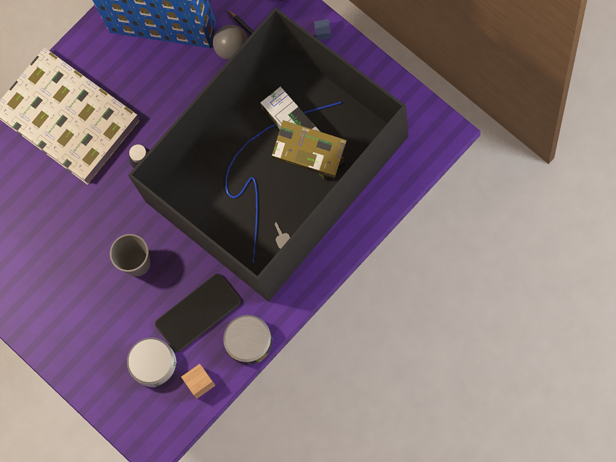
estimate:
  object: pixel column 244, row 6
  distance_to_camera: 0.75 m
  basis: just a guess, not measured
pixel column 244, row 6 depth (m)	3.02
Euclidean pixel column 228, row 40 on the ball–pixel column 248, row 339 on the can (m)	0.56
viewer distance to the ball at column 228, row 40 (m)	2.94
